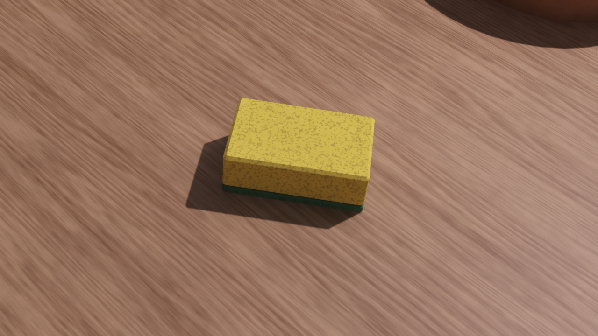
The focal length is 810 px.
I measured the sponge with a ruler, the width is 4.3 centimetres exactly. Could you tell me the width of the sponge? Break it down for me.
Actual size ≈ 4.3 cm, as given
So the width is 4.3 cm.
